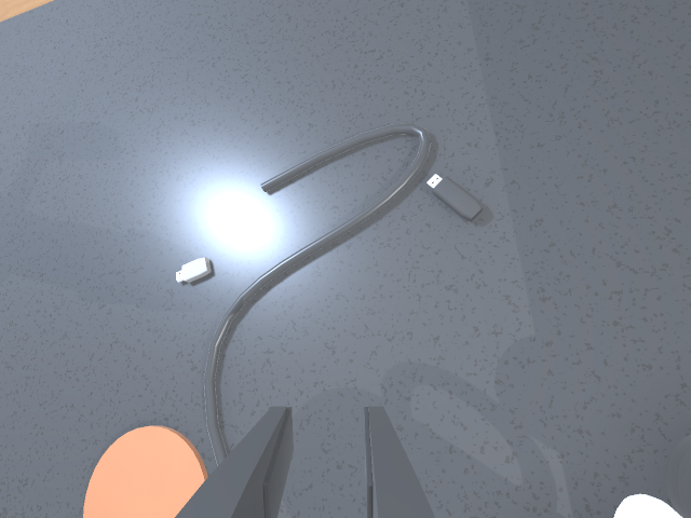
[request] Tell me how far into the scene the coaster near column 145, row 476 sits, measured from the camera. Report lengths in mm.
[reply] 240 millimetres
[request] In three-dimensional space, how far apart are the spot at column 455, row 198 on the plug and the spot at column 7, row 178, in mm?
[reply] 427 millimetres
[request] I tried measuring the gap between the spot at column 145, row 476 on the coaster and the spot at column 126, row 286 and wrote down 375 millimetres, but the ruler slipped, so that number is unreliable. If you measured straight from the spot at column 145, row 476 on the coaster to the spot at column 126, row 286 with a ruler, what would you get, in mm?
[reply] 135 millimetres
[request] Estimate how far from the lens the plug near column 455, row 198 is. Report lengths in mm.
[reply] 228 millimetres
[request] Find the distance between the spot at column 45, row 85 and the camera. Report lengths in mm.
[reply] 395 millimetres
